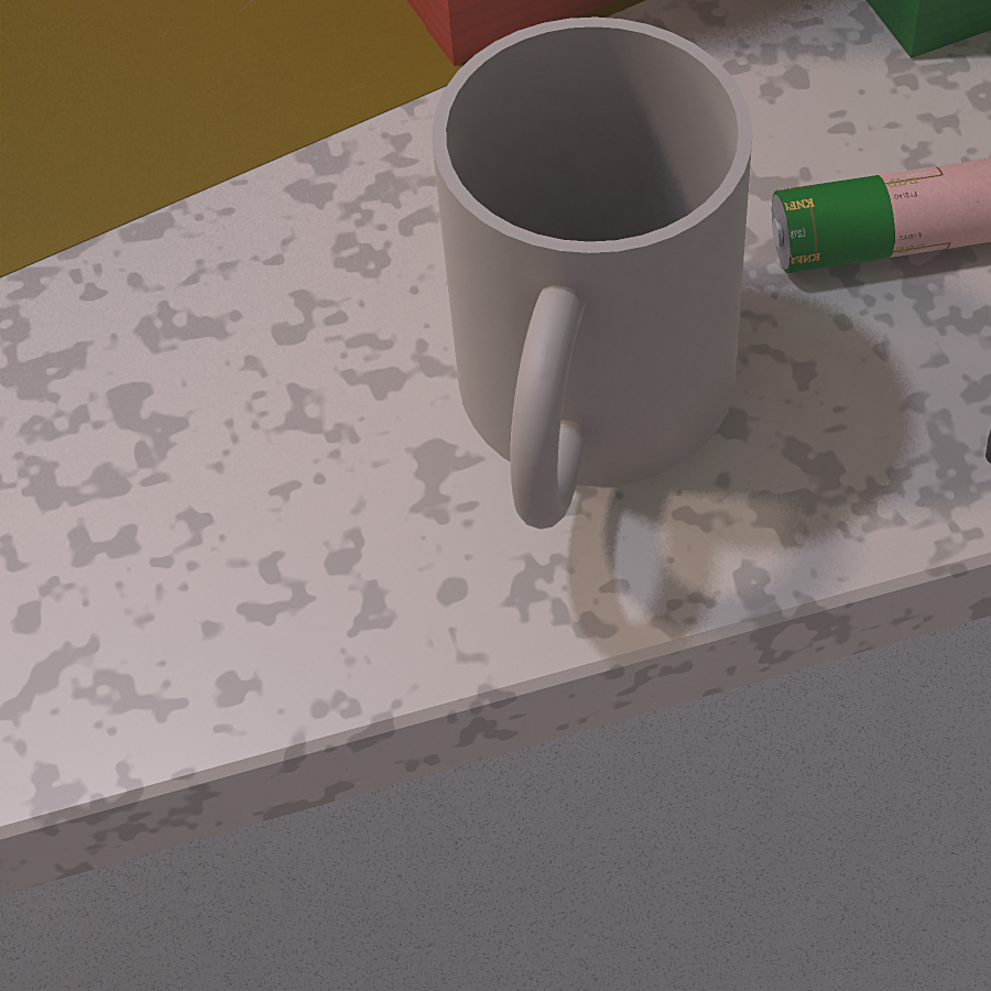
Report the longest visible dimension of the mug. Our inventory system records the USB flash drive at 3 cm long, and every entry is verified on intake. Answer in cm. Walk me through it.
Depth ~ 48.4 cm
Opposite edges: (579, 17), (630, 481)
Size in pixels = sqrt((630 - 579)**2 + (481 - 17)**2) = 467 px
Focal length ~ 2120 px
Real size = depth * size in pixels / focal length = 48.4 * 467 / 2120 = 10.7 cm
